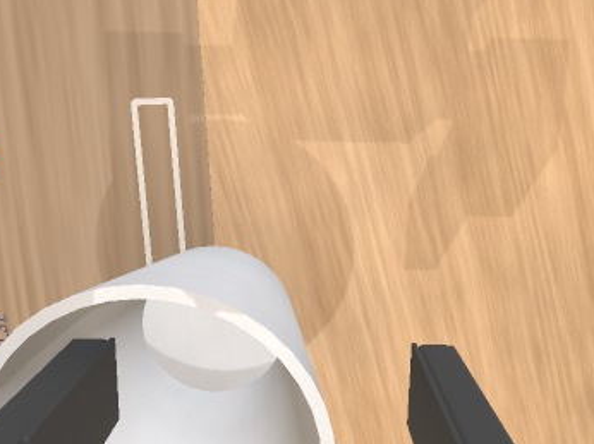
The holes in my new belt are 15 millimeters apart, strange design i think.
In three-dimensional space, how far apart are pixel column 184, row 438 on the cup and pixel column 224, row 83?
115 millimeters
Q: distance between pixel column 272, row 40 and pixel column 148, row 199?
68 millimeters
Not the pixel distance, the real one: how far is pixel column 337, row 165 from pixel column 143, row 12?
80 millimeters
